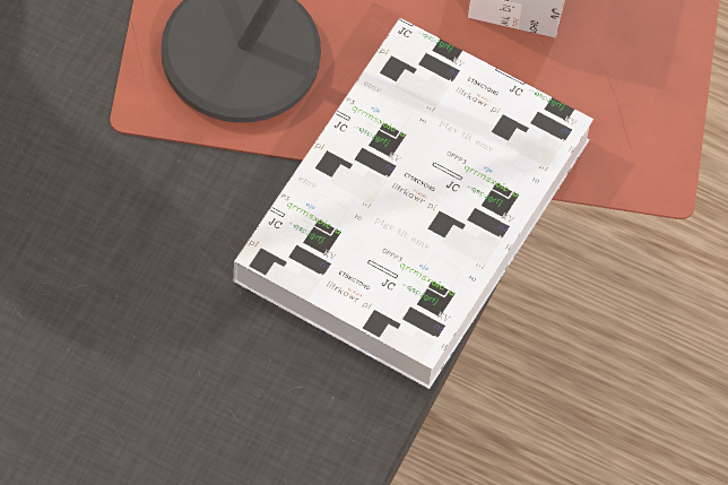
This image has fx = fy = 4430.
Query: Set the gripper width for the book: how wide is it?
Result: 0.18m
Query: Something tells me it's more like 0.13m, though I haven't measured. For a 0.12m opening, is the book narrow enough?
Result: no
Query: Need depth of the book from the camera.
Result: 3.34m
